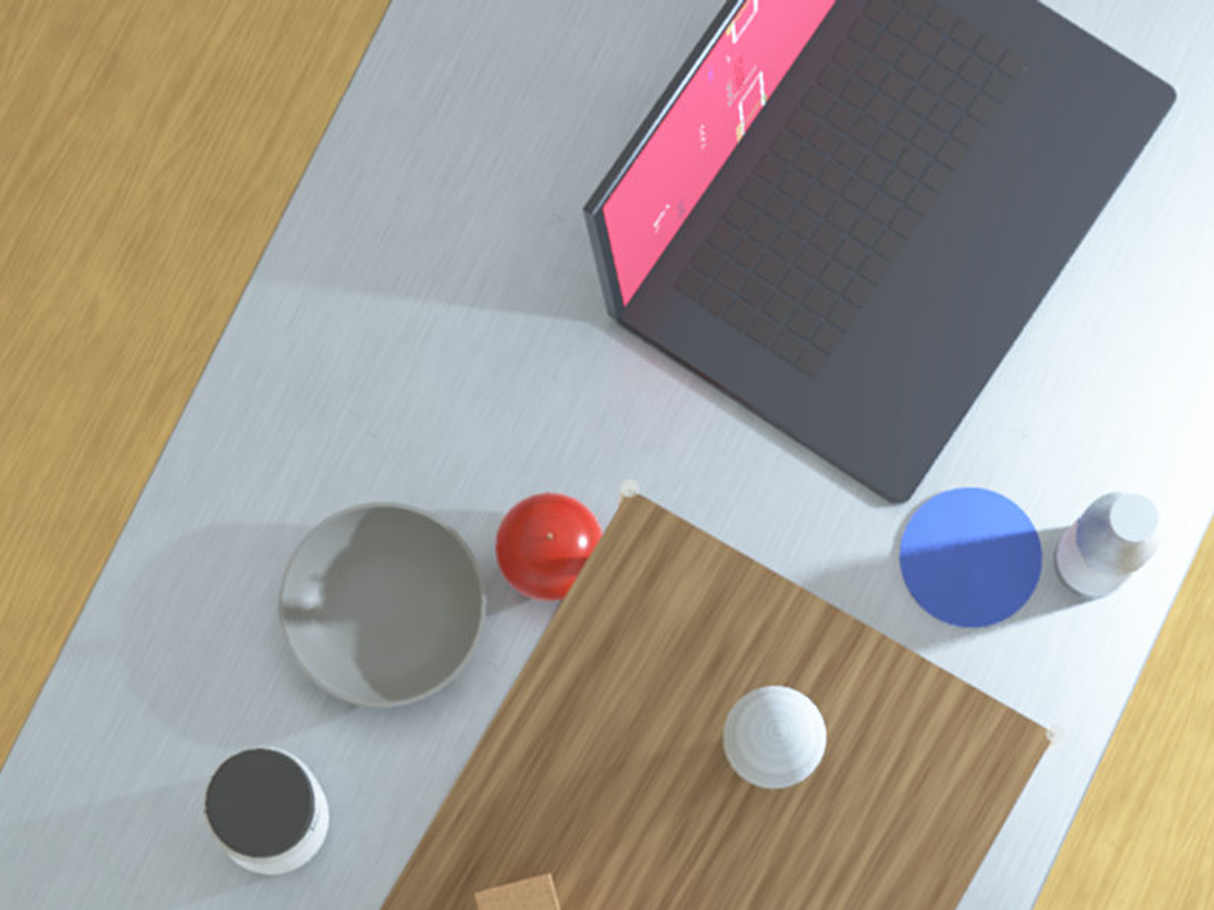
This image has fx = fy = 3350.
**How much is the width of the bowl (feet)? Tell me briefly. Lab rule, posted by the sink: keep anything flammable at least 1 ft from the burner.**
I'd estimate 0.4 ft.

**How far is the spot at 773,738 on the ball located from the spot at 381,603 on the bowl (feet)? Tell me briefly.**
roughly 1.4 ft

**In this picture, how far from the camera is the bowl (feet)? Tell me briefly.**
7.2 ft from the camera.

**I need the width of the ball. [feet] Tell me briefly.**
I'd put it at 0.2 ft.

